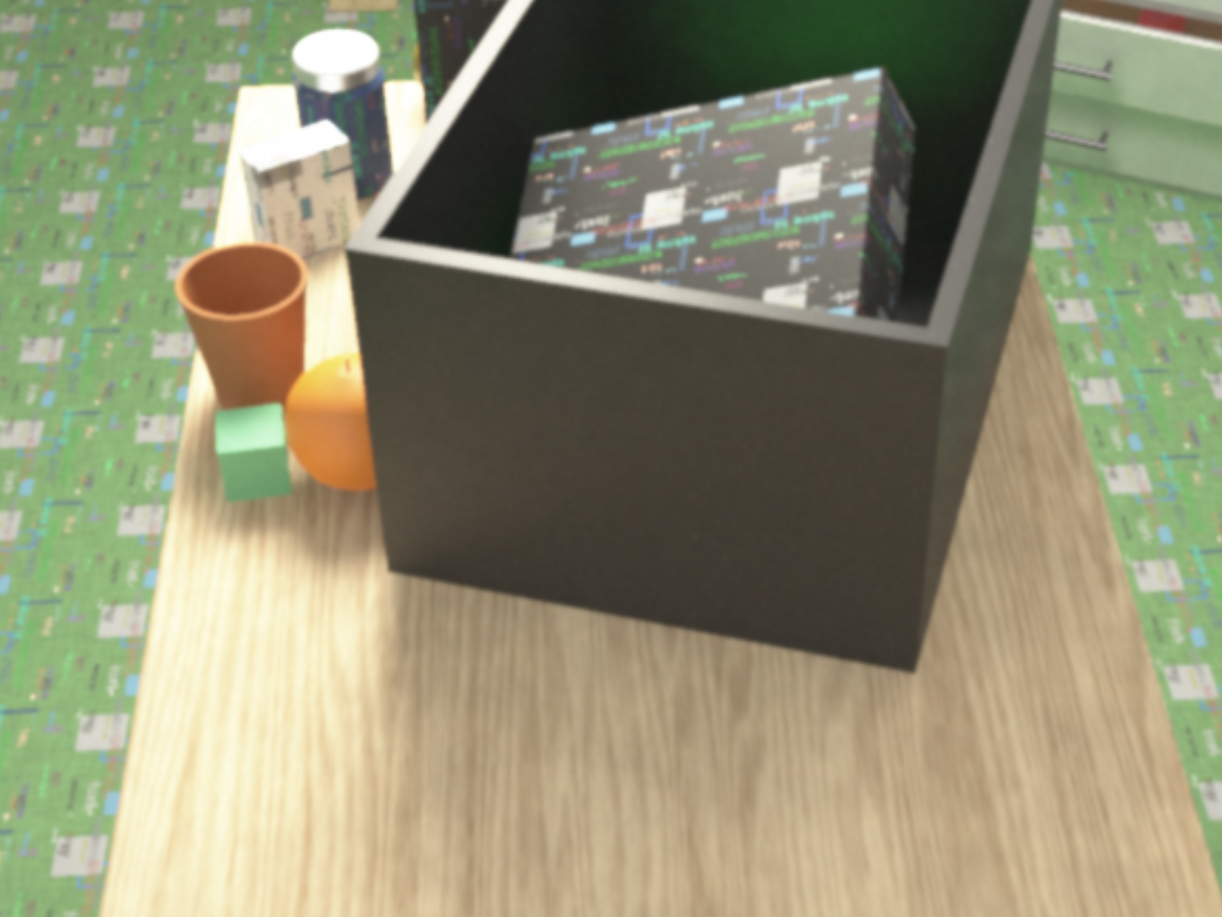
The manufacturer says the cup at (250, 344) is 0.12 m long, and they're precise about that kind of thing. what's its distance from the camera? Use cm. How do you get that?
Real size ≈ 12.0 cm (your figure)
Endpoints: (241, 243), (241, 407)
Size in the image = 407 − 243 = 164 px
Focal length ≈ 2180 px
Distance from the camera = focal length × real size / size in the image = 2180 × 12.0 / 164 = 159.5 cm
